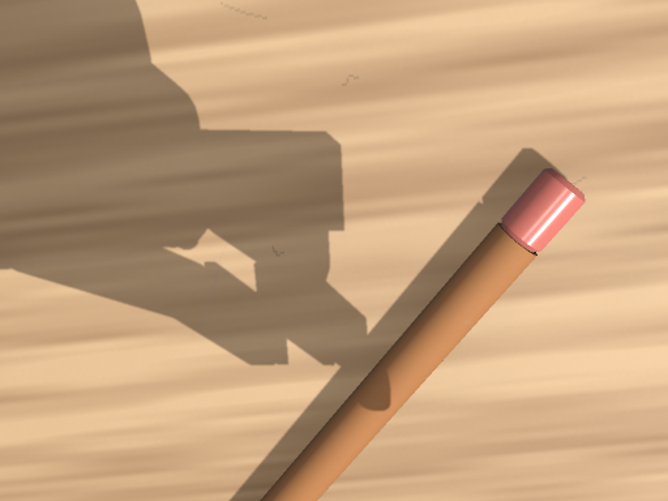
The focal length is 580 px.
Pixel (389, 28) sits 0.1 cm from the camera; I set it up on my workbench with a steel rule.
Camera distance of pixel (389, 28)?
Roughly 9.9 cm. The 0.1 cm figure must have the wrong number or unit.

